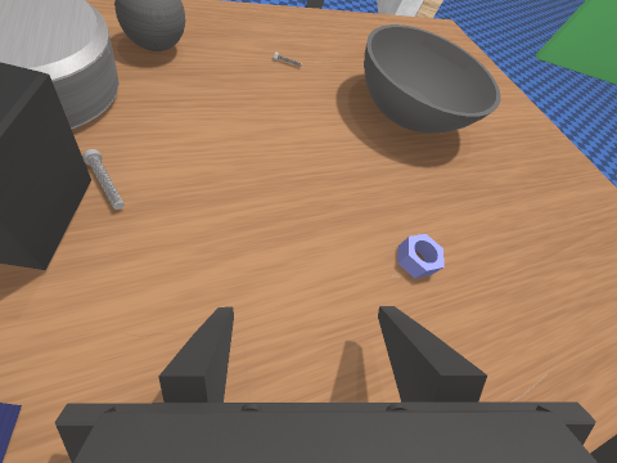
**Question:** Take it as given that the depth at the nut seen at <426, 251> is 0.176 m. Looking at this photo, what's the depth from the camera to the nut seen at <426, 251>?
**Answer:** 0.176 m.

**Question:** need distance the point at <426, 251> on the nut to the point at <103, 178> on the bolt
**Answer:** About 0.162 m.

